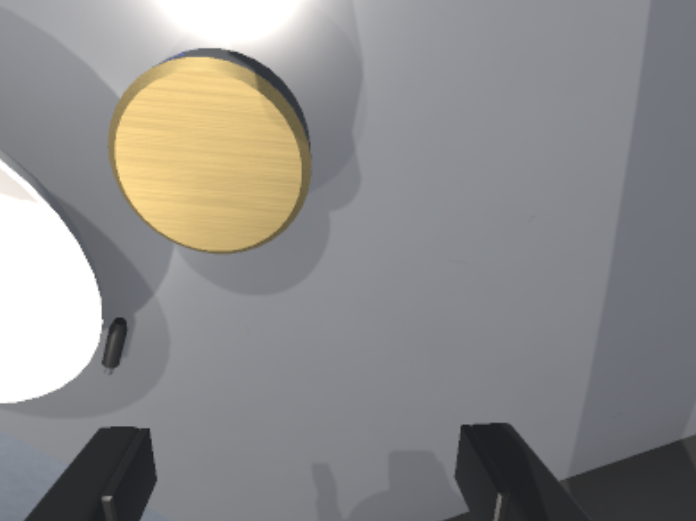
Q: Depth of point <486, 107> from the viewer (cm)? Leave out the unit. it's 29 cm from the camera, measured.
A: 29
